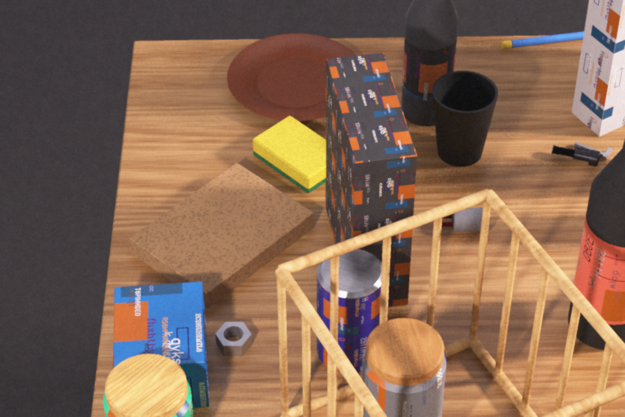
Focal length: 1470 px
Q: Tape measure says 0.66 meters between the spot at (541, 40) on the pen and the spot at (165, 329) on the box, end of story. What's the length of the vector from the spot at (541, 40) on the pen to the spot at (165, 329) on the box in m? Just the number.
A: 0.66
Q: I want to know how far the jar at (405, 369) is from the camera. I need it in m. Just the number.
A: 1.25
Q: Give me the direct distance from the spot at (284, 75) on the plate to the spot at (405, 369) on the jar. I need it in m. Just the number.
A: 0.58
